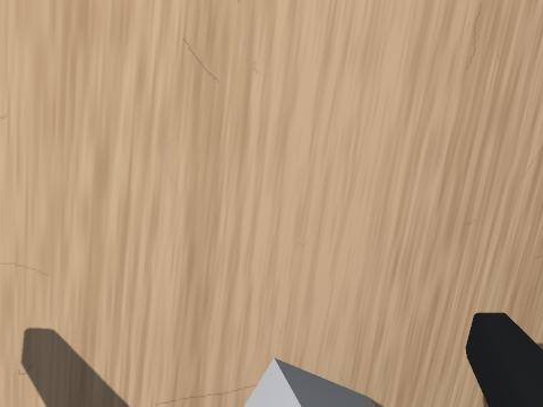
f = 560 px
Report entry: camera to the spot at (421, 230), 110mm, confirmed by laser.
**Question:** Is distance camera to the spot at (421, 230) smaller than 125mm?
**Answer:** yes

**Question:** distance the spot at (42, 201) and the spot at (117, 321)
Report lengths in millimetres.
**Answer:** 25mm

